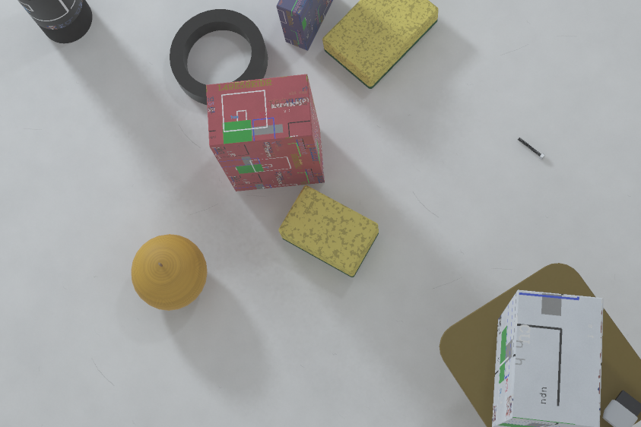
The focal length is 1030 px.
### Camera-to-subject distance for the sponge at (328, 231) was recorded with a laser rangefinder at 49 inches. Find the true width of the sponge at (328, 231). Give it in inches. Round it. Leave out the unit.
3

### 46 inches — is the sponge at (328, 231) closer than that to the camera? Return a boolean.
false

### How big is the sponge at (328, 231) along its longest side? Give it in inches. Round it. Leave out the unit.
4

